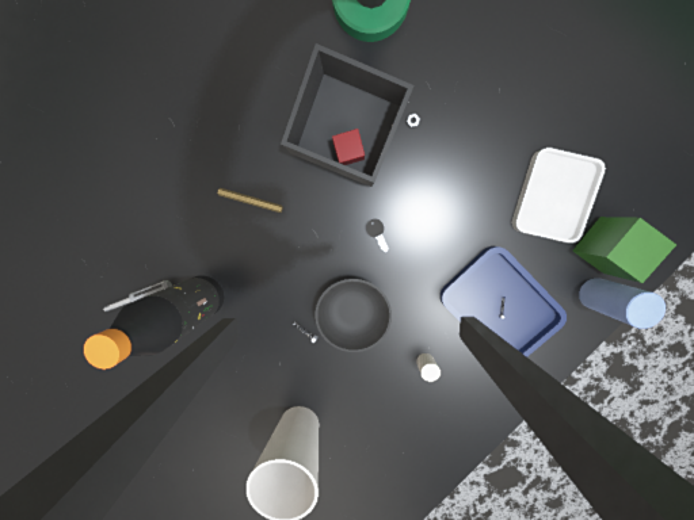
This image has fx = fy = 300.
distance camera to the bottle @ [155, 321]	11.1 inches
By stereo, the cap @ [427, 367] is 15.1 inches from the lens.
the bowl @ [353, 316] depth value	15.8 inches
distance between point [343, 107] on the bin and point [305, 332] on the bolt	11.6 inches
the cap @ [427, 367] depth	15.1 inches
